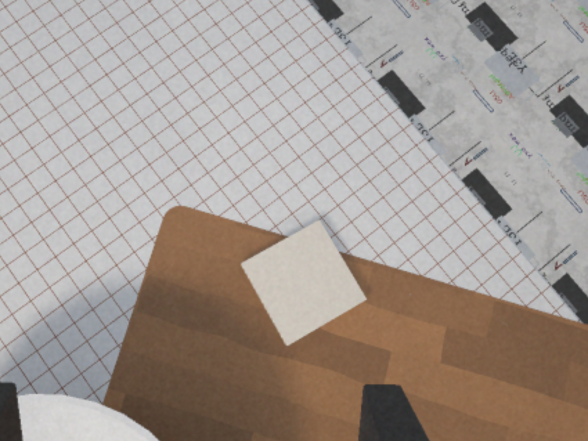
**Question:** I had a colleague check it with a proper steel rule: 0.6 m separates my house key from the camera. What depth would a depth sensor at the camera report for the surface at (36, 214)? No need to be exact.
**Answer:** 0.33 m.

